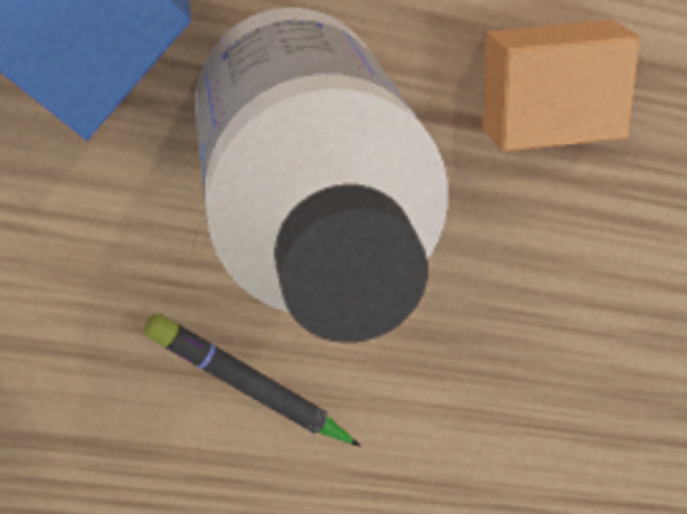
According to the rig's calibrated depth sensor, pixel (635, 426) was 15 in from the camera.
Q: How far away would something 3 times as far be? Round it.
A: 45 in
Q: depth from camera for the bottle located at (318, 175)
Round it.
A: 8 in
